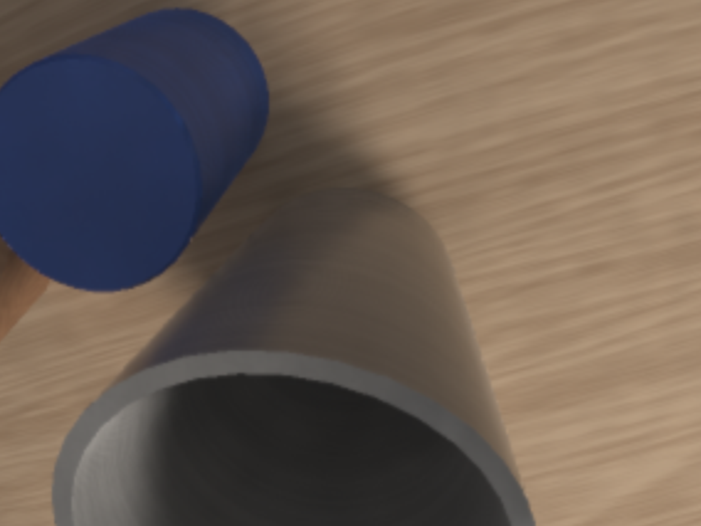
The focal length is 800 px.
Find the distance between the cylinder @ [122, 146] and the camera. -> Estimated at 11.2 centimetres.
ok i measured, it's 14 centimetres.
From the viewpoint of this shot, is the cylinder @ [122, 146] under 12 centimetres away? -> No
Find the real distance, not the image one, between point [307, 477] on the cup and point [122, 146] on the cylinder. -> 9.4 centimetres
